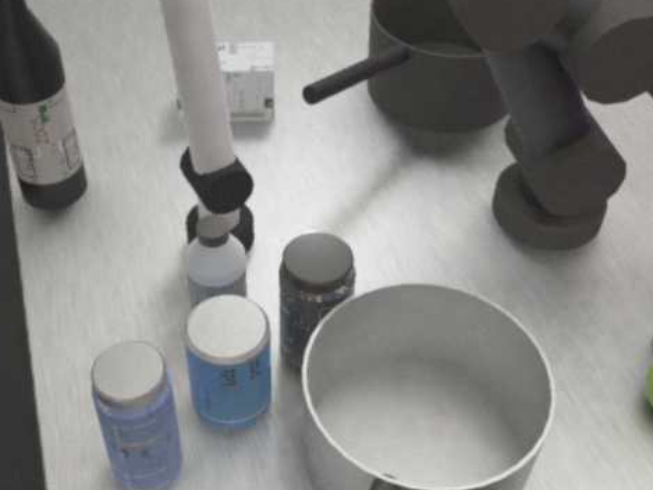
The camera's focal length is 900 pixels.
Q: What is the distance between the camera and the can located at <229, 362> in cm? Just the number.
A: 74.2
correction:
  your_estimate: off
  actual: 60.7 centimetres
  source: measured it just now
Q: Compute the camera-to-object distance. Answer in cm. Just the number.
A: 60.7
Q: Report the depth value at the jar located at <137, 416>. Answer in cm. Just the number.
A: 56
